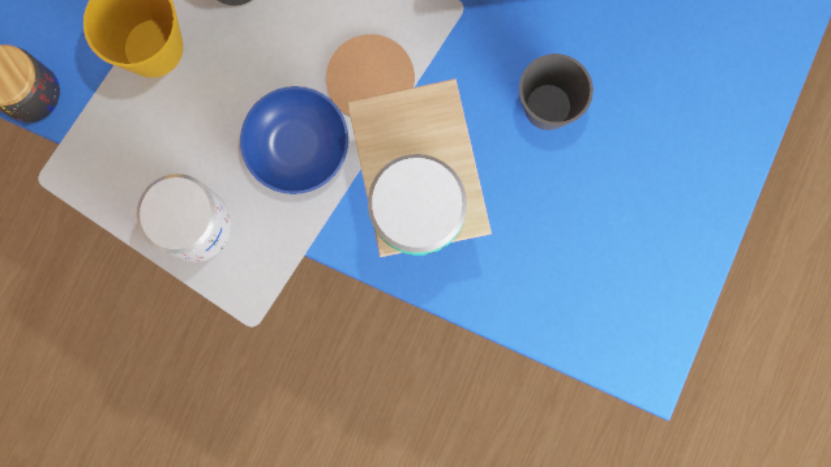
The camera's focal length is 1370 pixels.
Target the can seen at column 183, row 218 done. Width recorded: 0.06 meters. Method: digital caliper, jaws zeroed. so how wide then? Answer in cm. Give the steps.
True span = 6.0 cm, as given
Answer: 6.0 cm
